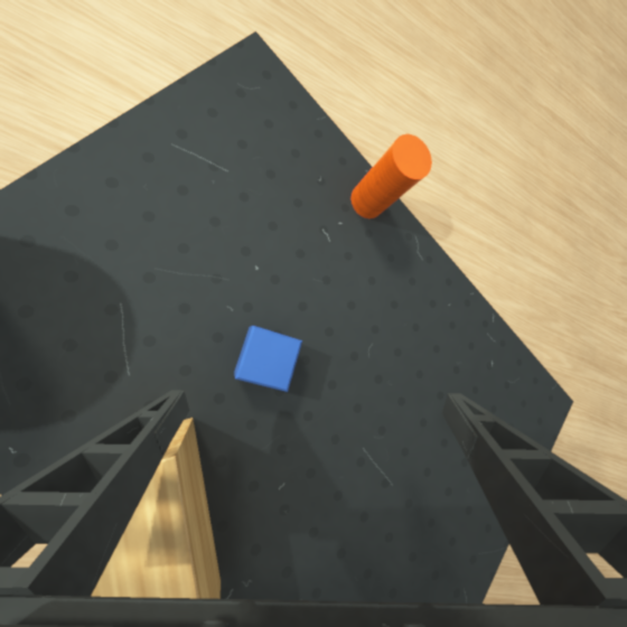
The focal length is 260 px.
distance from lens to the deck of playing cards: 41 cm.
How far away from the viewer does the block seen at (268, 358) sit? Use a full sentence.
Relative to the camera, the block seen at (268, 358) sits at a depth of 14.9 cm.

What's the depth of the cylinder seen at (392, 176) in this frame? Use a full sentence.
In camera coordinates, the cylinder seen at (392, 176) has a depth of 16.3 cm.

